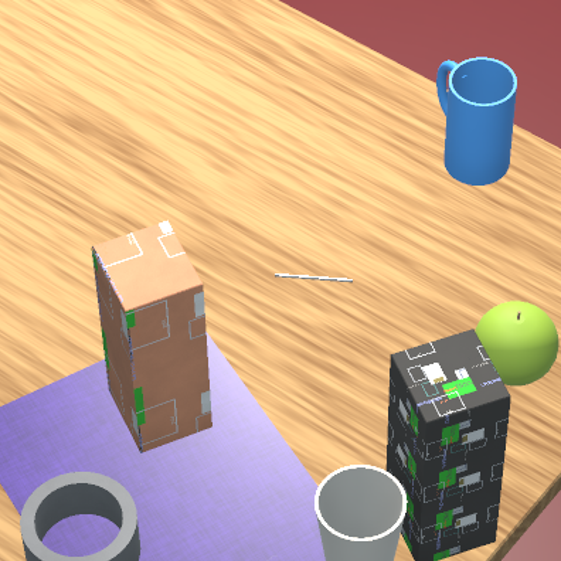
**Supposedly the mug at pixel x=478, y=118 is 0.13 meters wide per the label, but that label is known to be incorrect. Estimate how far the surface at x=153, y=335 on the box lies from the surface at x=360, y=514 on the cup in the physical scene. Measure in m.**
0.23

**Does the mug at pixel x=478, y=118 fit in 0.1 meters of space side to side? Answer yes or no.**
Yes

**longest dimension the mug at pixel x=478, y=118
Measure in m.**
0.12

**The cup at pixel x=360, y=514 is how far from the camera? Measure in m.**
1.97

